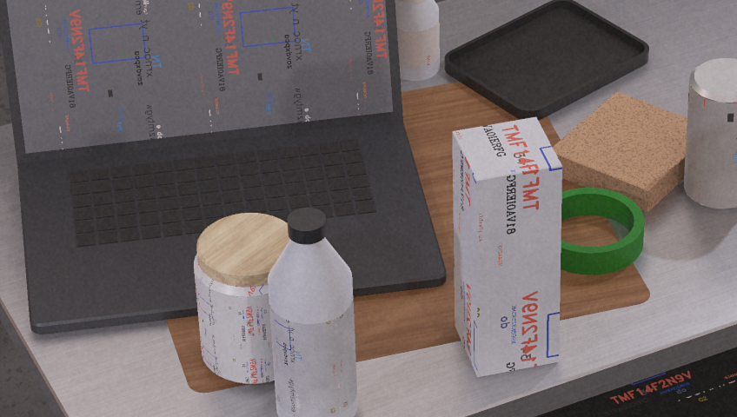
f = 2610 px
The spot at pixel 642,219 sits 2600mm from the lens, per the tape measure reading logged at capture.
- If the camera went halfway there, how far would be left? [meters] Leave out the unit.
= 1.3
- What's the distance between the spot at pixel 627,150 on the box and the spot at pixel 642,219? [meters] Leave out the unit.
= 0.12
